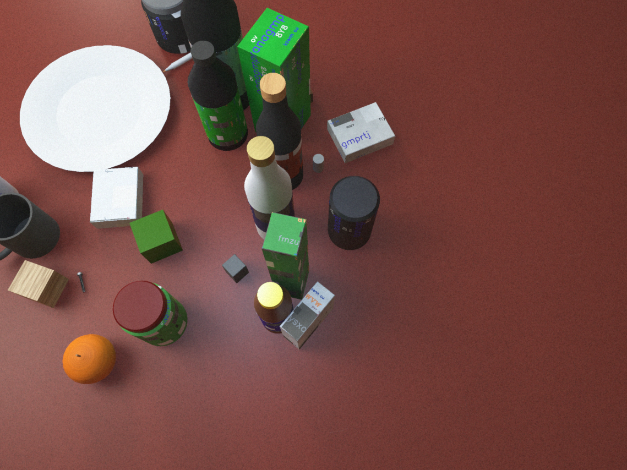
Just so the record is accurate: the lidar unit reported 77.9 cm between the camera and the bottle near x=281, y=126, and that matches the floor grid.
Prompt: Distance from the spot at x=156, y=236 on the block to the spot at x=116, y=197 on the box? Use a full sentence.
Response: Between the spot at x=116, y=197 on the box and the spot at x=156, y=236 on the block, the distance is 12.6 cm.

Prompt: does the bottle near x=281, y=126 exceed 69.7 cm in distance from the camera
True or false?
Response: True

